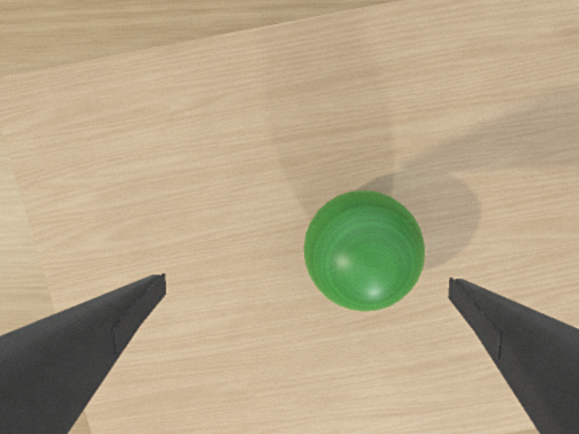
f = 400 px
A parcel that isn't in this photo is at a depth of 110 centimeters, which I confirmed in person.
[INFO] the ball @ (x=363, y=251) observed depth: 19 centimeters
